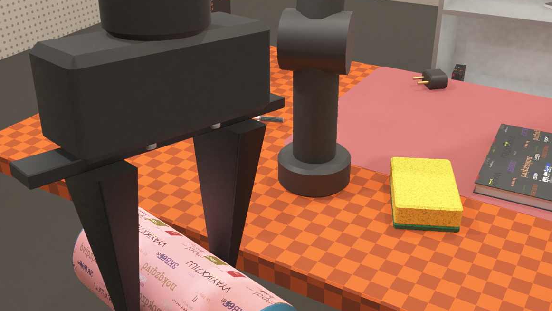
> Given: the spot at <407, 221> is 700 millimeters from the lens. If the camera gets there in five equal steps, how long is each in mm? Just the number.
140
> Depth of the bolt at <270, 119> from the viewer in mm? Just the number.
944
